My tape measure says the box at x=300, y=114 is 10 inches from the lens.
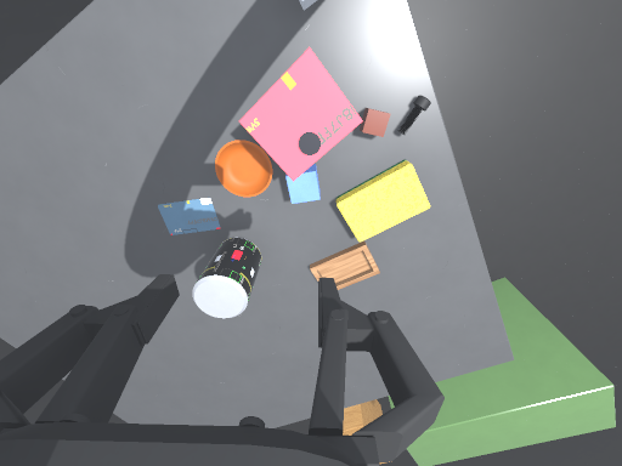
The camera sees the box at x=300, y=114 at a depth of 10 inches.
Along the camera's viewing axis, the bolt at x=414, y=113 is 12.6 inches out.
